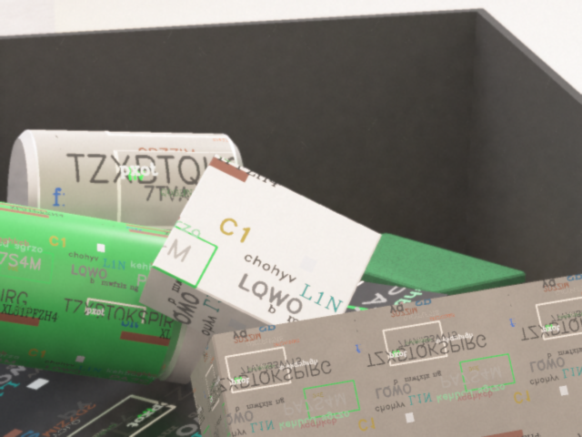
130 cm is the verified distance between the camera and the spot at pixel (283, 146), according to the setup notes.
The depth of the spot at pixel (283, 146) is 130 cm.
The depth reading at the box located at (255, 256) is 97.3 cm.
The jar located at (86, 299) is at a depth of 97.9 cm.
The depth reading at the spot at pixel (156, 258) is 96 cm.
